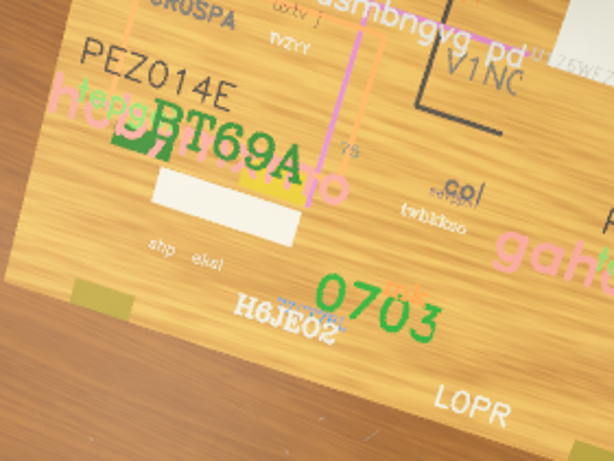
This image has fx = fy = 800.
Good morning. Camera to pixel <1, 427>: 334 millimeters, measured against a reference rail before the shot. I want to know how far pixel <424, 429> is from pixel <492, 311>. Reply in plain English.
The direct distance between pixel <424, 429> and pixel <492, 311> works out to 54 millimeters.
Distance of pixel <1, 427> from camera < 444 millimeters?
yes
